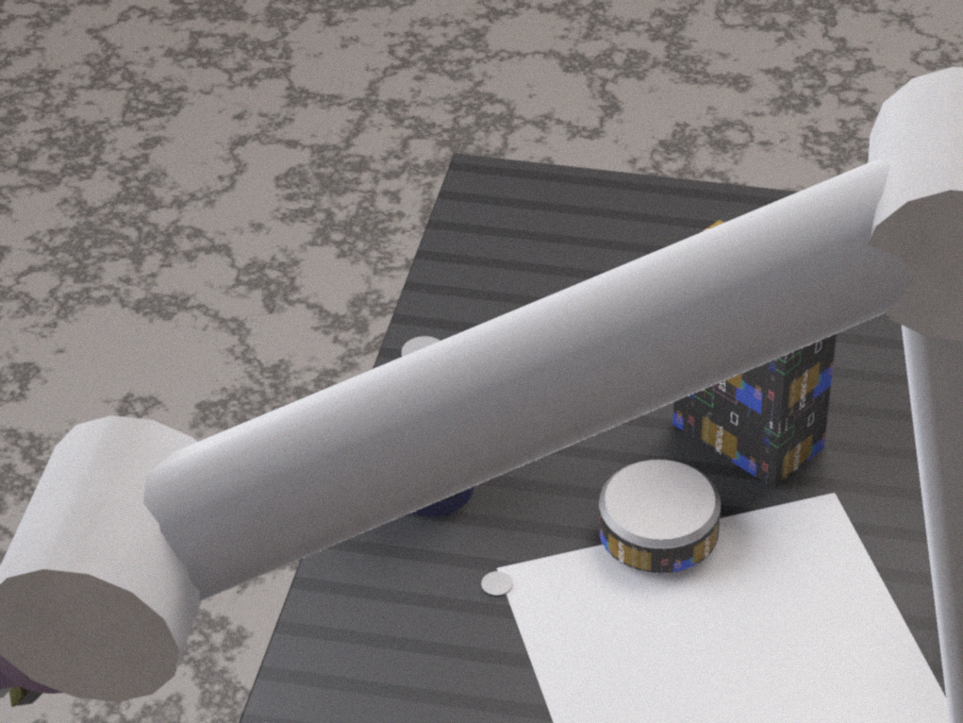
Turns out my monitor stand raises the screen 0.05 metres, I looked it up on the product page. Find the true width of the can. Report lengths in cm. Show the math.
Depth ≈ 146.5 cm
Edges: (599, 516), (719, 516)
Size in pixels = 719 - 599 = 120 px
Focal length ≈ 2120 px
True size = depth · size in pixels / focal length = 146.5 · 120 / 2120 = 8.3 cm
